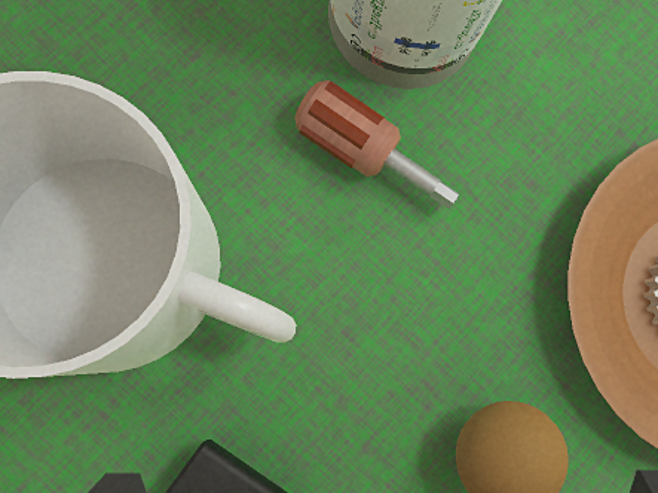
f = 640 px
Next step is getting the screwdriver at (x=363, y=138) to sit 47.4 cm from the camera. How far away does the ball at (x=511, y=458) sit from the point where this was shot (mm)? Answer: approximately 221 millimetres
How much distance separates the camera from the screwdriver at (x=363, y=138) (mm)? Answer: approximately 256 millimetres
